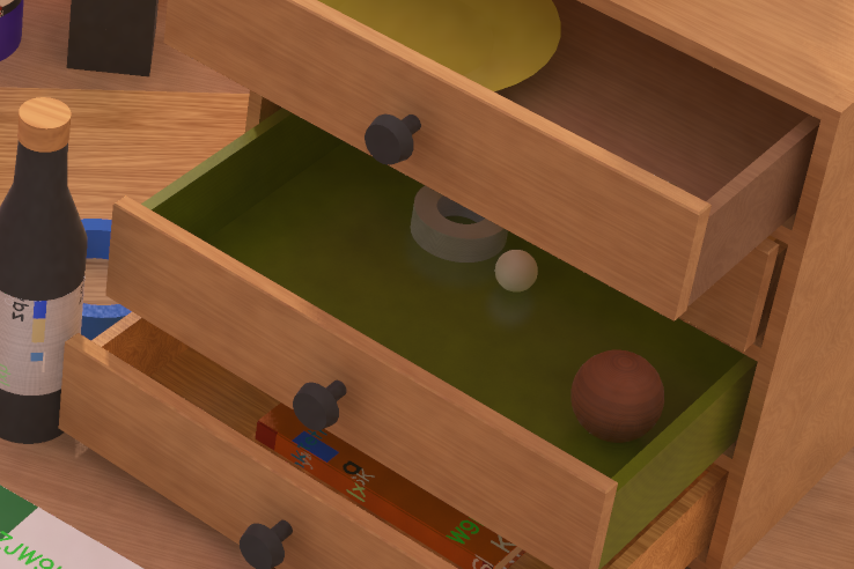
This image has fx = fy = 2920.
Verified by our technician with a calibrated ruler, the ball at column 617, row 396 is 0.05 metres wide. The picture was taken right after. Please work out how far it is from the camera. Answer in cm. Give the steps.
True span = 5.0 cm, as given
Edges: (571, 396), (663, 396)
Span in the image = 663 - 571 = 92 px
Depth = focal length × true span / span in the image = 2920 × 5.0 / 92 = 158.7 cm
